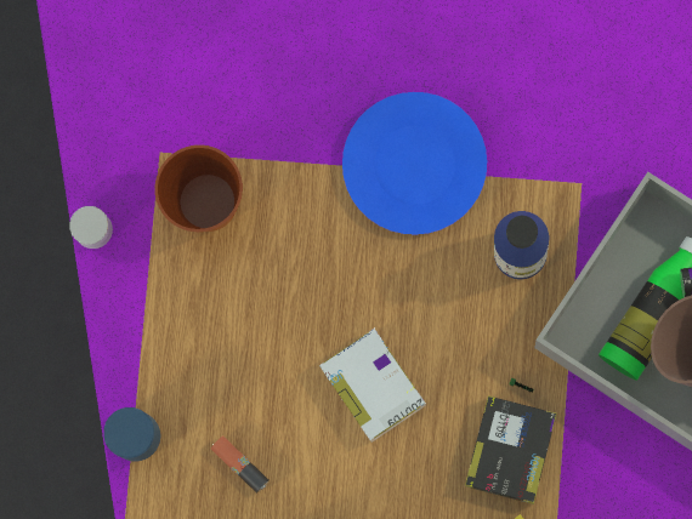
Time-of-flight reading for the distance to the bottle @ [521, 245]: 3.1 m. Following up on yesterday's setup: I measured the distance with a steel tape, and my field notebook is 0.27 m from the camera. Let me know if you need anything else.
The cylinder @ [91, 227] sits 3.28 m from the camera.
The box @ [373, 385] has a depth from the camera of 3.24 m.
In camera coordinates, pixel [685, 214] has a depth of 3.27 m.
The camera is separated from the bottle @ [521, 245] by 3.1 m.
